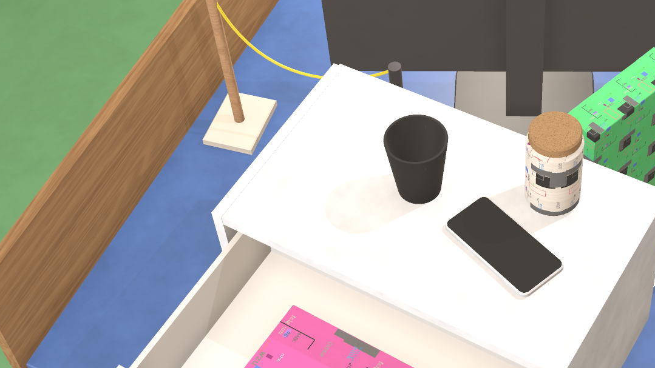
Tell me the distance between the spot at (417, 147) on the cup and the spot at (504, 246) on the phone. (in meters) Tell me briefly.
My estimate is 0.17 m.

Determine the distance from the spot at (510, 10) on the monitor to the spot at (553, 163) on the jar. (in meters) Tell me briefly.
I'd say 0.43 m.

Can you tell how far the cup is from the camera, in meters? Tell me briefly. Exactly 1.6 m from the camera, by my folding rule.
The answer is 1.6 m.

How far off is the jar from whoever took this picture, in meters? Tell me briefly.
The camera is 1.48 m from the jar.

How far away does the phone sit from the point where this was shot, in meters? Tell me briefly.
That's 1.53 m.

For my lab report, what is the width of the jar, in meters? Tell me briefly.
0.06 m wide.

